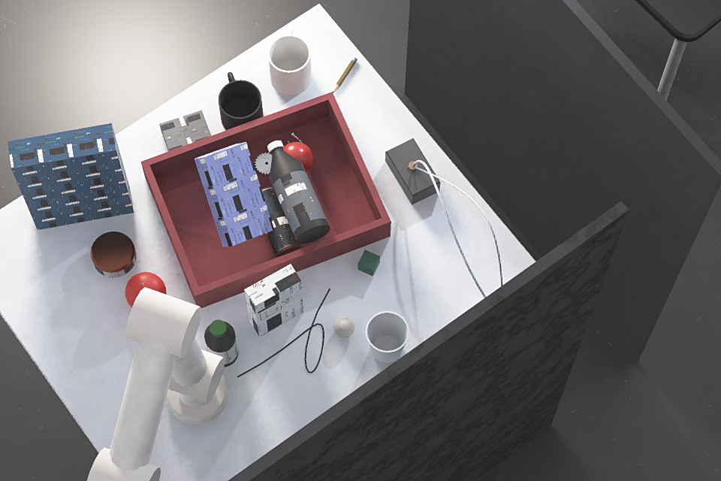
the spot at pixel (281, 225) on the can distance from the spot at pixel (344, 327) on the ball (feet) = 0.8
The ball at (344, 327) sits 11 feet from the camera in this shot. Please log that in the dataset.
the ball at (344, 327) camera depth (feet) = 11
